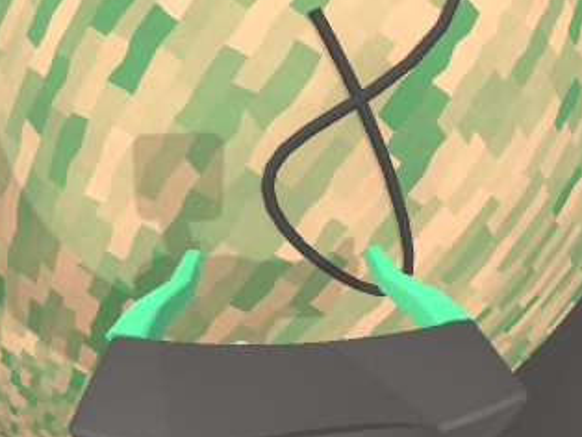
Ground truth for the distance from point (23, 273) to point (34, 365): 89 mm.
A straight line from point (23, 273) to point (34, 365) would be 89 mm long.
